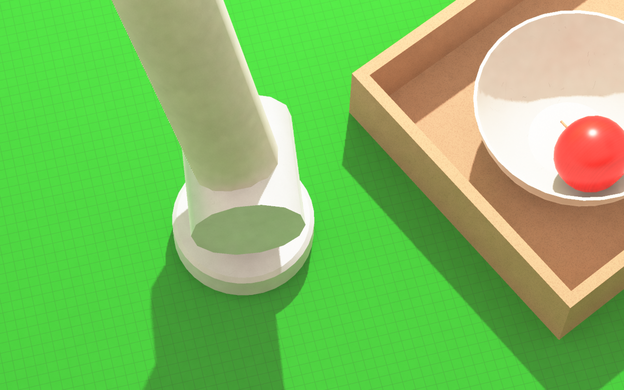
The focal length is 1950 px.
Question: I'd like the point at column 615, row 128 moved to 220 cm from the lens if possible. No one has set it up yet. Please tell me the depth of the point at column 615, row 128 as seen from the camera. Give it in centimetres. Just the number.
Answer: 178

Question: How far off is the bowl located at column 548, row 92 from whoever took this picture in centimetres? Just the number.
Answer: 187

